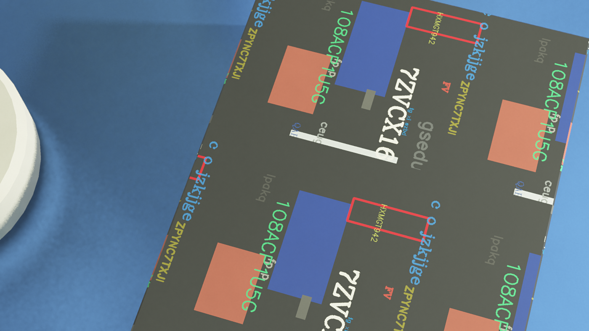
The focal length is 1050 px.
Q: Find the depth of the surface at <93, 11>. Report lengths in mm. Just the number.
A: 580
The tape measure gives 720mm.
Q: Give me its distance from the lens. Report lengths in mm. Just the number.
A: 720
